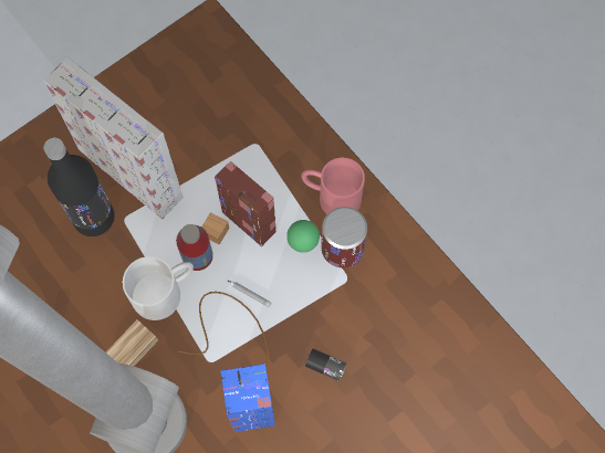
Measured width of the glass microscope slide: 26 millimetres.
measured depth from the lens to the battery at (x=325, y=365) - 1623 millimetres
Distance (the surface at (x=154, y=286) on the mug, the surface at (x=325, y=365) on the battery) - 328 millimetres
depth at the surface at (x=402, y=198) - 2656 millimetres
